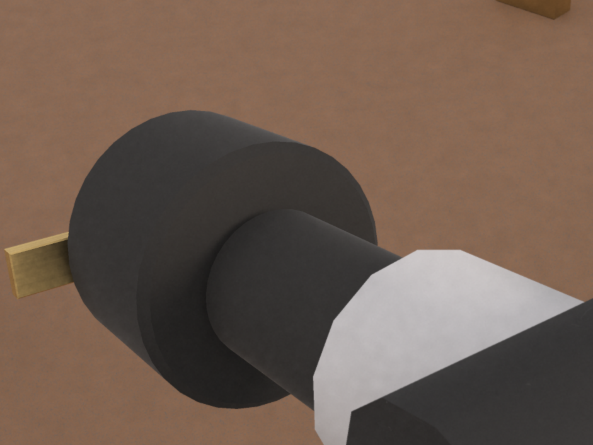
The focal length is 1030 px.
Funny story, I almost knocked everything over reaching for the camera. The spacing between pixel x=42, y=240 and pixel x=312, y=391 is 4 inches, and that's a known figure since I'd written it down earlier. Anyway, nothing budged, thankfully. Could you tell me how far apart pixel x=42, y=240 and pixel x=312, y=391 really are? 4 inches
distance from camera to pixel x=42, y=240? about 10.7 inches
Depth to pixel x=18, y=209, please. about 77.2 inches
